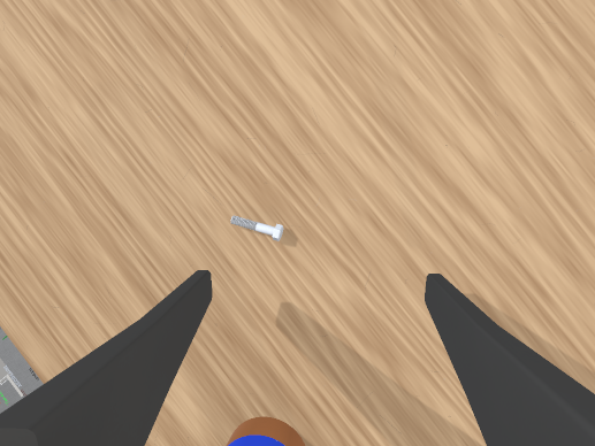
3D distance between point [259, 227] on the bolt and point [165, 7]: 5.1 inches
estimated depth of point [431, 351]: 7.3 inches
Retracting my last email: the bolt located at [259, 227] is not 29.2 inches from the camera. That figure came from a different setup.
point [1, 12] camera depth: 8.3 inches
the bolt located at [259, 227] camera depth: 7.5 inches
